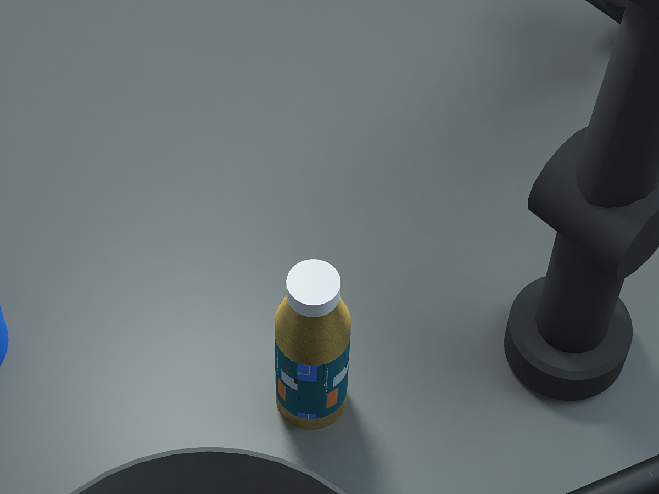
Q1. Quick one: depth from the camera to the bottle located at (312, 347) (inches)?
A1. Around 34.9 in

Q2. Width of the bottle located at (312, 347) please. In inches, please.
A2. Around 1.7 in

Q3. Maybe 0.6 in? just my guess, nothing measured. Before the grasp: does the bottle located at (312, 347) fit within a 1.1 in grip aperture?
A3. No

